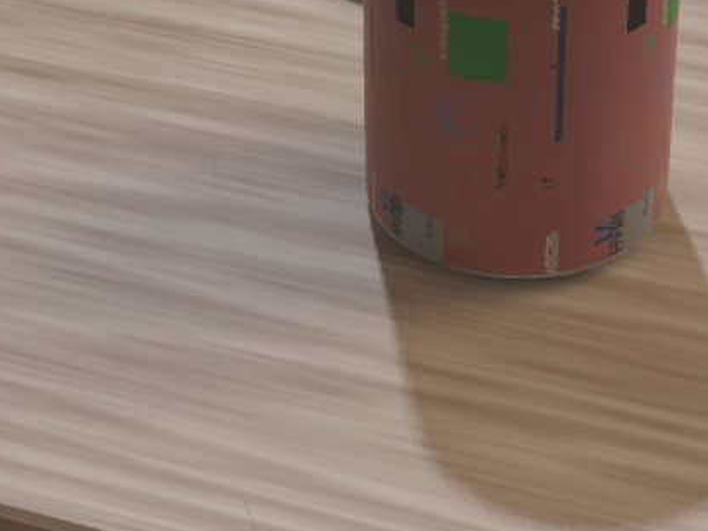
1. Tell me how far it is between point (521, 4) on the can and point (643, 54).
3.8 centimetres
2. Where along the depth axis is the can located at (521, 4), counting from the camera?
64.7 centimetres
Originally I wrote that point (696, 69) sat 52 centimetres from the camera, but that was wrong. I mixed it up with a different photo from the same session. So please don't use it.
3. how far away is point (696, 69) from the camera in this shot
76.8 centimetres
